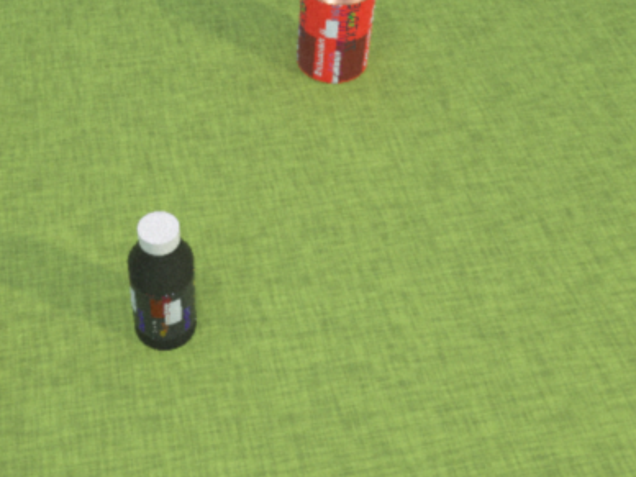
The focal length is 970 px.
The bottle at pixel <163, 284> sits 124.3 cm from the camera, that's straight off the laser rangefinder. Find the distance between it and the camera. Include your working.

Distance from the camera = 124.3 cm (given)
There's nothing to calculate: the depth is 124.3 cm.
